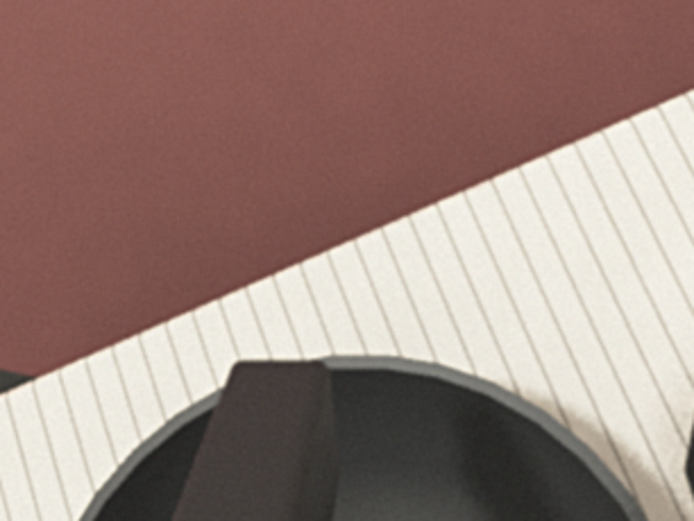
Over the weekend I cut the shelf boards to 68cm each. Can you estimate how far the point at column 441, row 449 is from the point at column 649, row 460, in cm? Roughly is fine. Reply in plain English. Somewhere around 6cm.
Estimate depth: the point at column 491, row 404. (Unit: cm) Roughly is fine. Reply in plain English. About 18cm.
